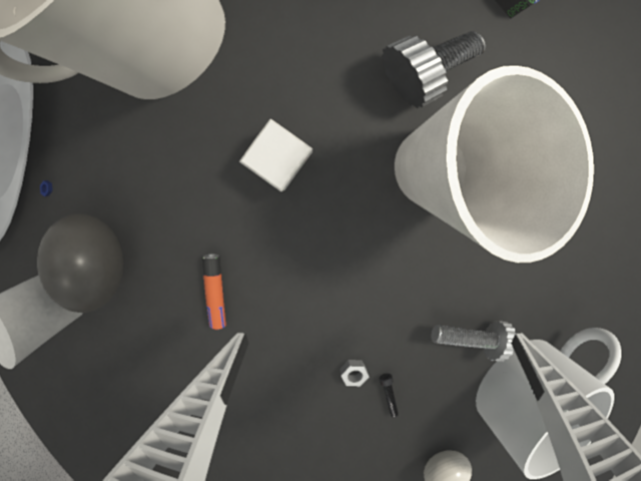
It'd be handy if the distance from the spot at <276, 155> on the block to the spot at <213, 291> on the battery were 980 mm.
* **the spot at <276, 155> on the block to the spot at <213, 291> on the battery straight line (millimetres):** 85
